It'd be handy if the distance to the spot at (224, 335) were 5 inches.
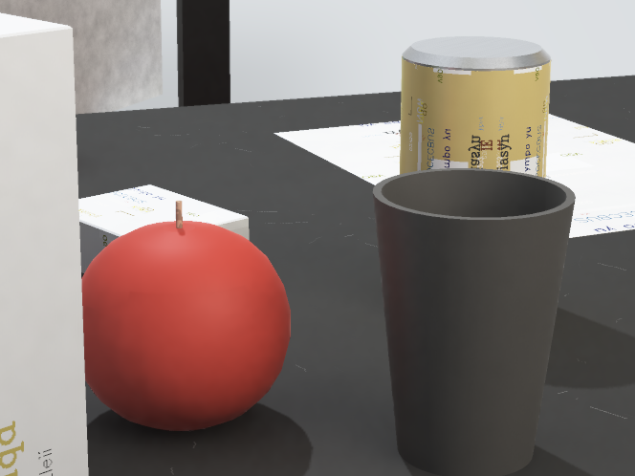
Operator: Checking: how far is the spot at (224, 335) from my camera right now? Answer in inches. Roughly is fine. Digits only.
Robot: 22
